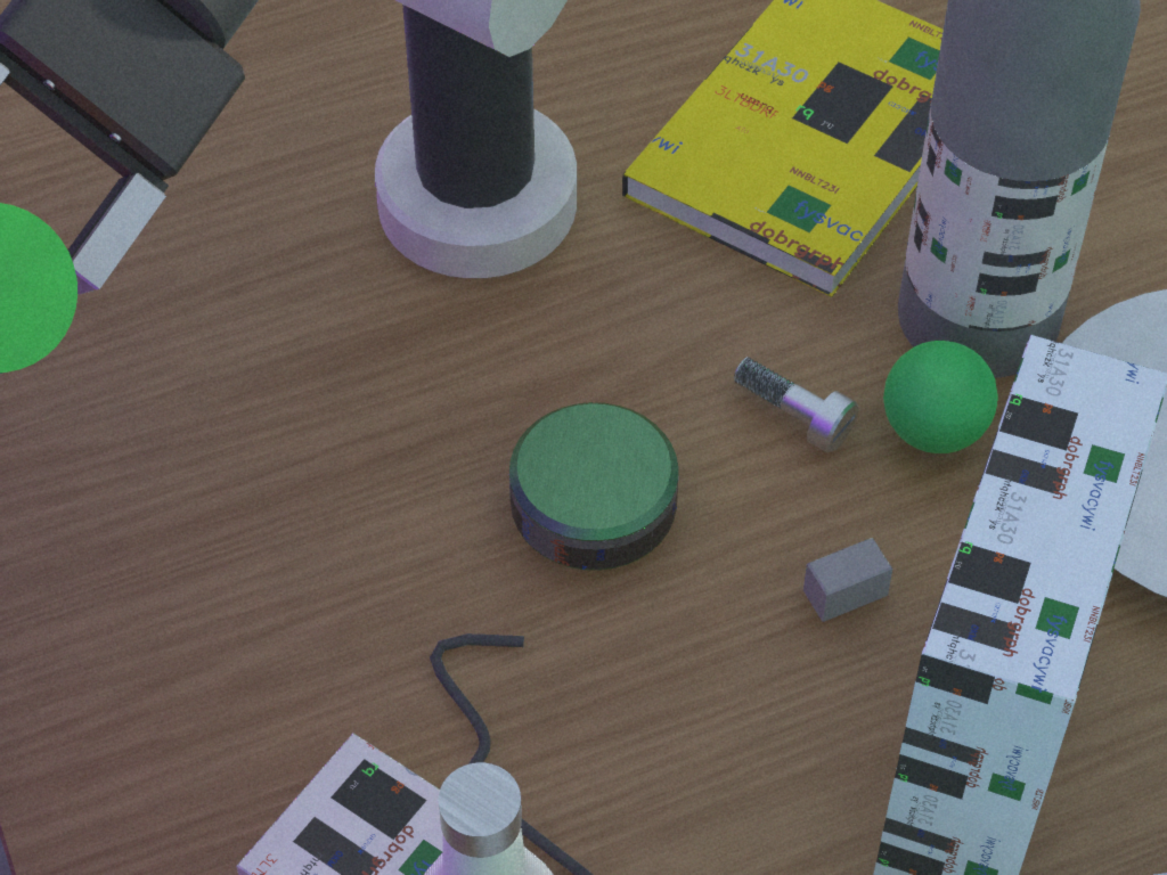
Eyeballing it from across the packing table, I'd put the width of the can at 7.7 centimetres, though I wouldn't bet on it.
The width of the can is 8.3 centimetres.
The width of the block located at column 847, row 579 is 3 centimetres.
